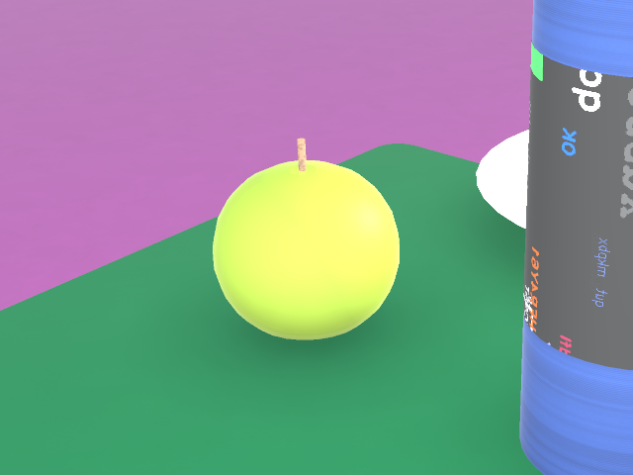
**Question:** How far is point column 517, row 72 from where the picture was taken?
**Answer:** Around 300.2 cm

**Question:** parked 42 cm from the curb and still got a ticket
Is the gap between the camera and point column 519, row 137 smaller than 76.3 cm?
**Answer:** Yes

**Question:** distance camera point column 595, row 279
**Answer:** Around 31.6 cm

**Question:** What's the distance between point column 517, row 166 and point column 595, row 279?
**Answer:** Around 20 cm

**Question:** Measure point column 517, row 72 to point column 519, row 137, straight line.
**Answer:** Around 252.6 cm

